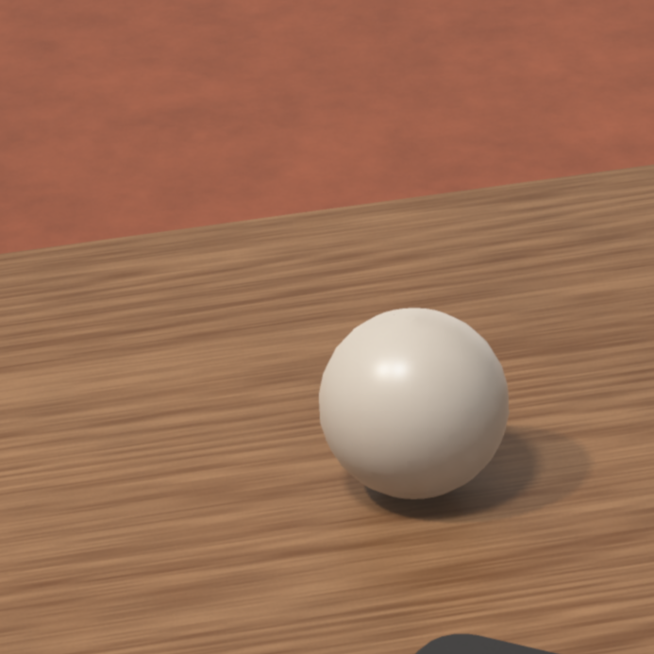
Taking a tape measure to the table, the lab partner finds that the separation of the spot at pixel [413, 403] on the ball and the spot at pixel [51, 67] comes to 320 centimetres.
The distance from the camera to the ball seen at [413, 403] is 108.7 centimetres.
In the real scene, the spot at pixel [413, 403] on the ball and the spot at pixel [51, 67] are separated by 320 centimetres, point to point.
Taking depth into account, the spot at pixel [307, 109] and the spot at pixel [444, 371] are 303.5 centimetres apart.
